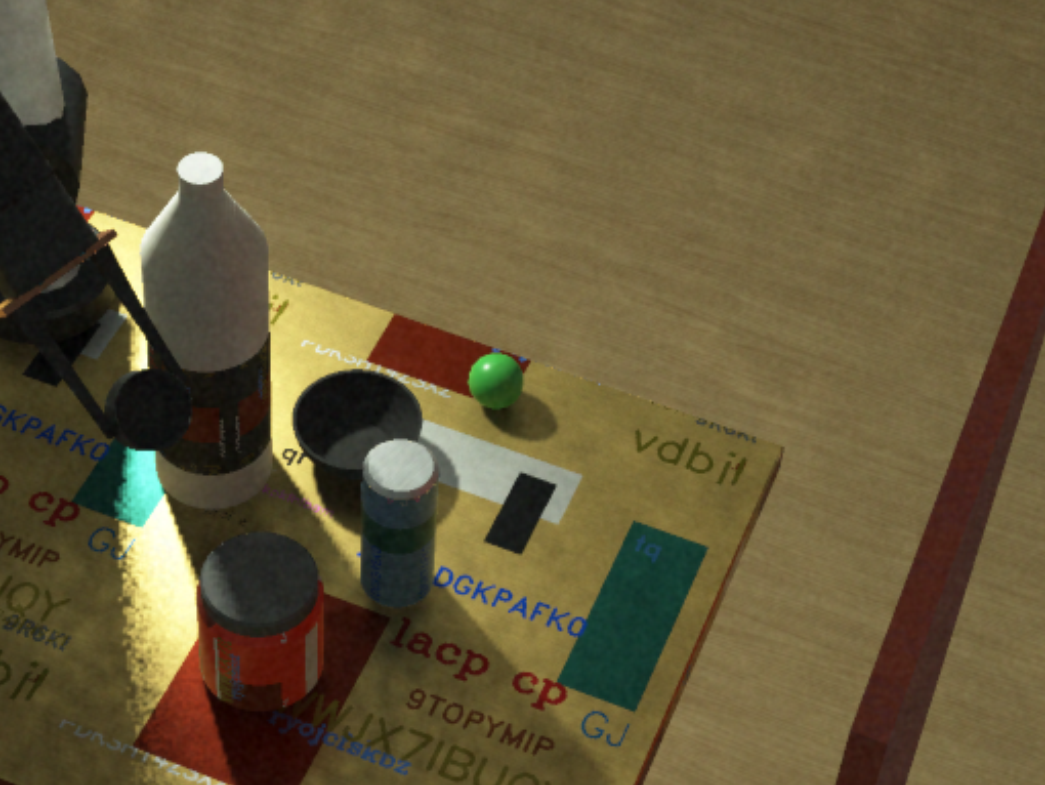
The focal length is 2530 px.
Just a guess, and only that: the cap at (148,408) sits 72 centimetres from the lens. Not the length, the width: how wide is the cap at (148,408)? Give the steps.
Depth: about 166.4 cm
Edge pixels: (105, 409), (191, 409)
Apparent size = 191 - 105 = 86 px
Actual size = depth * apparent size / focal length = 166.4 * 86 / 2530 = 5.7 cm
